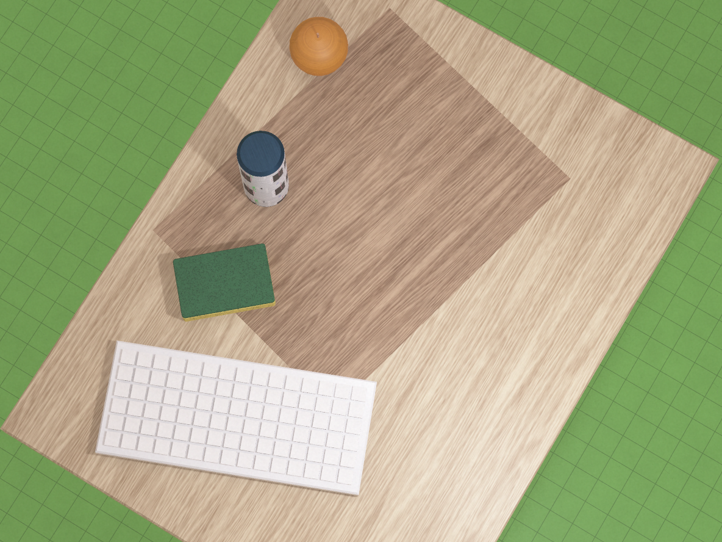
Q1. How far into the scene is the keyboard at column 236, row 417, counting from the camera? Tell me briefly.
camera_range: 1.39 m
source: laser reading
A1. Depth: 1.39 m.

